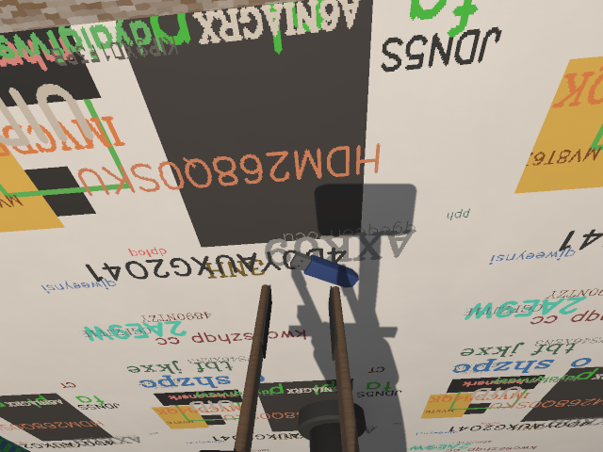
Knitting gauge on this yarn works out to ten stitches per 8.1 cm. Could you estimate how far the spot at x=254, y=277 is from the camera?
I'd say 21.8 cm.
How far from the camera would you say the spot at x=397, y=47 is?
Around 12.9 cm.
